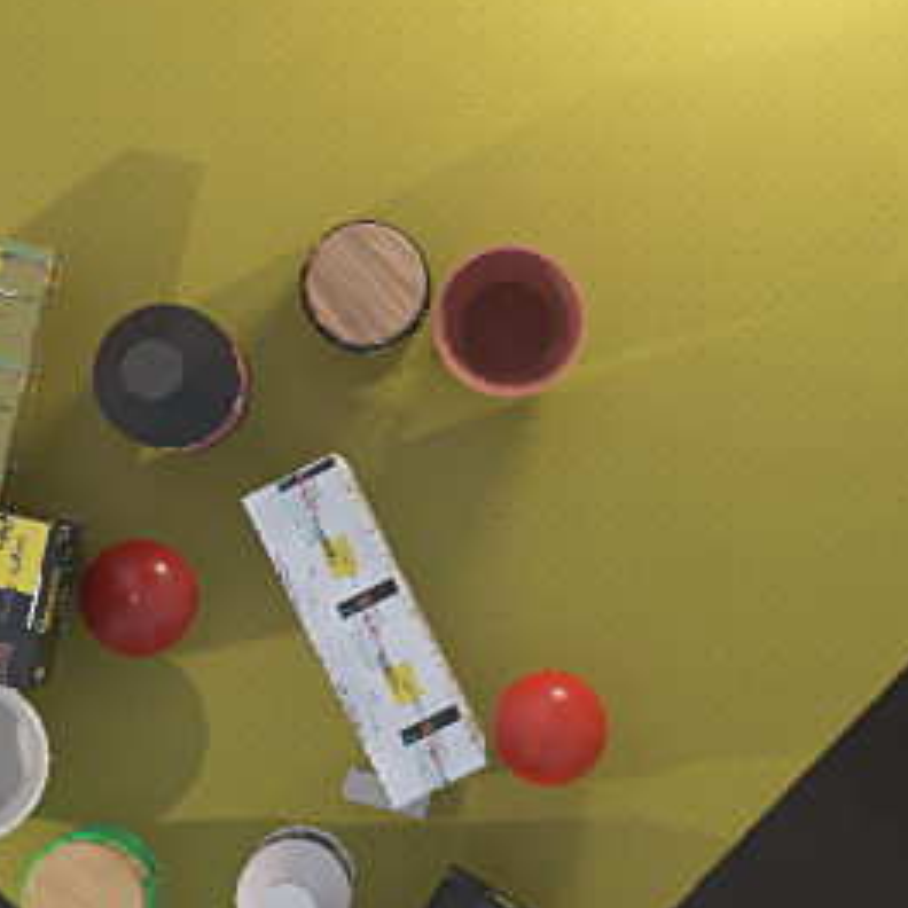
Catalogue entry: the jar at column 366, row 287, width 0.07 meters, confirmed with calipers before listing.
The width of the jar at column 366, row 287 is 0.07 meters.
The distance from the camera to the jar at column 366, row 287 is 2.75 meters.
